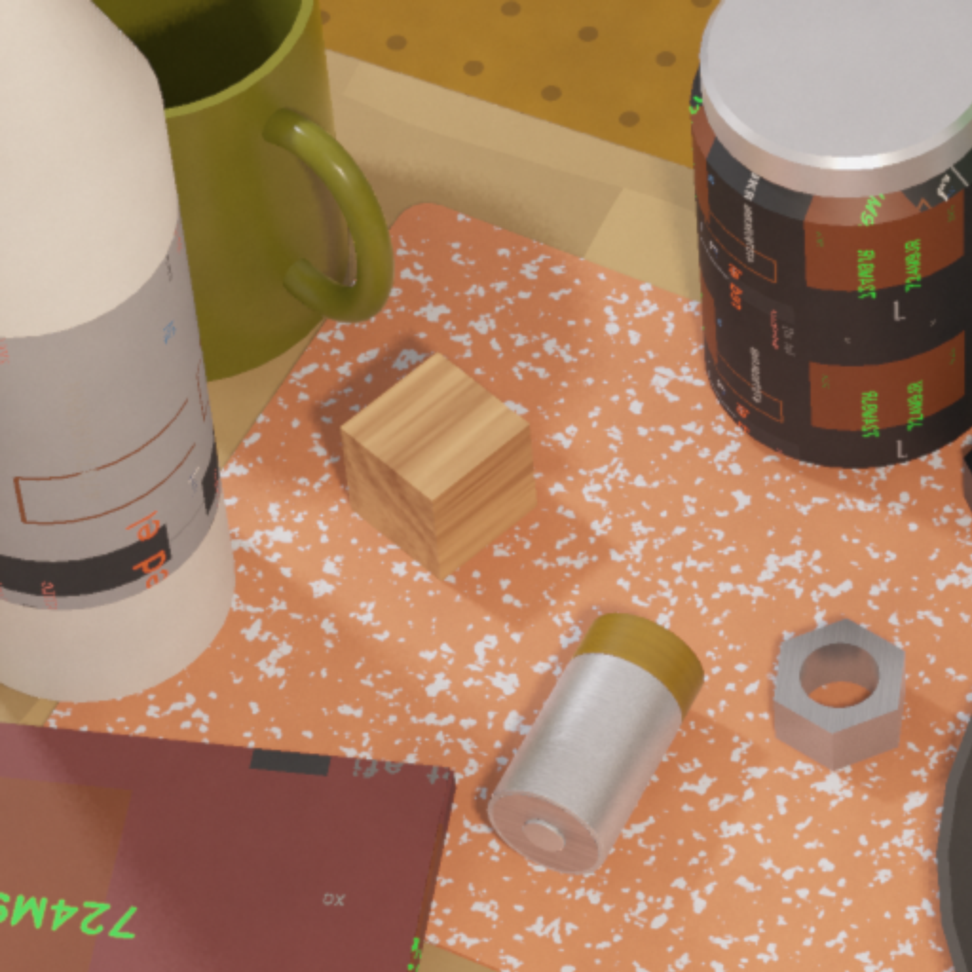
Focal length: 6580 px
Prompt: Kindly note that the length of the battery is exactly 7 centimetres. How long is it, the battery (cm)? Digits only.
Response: 7

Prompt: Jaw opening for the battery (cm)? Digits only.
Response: 3

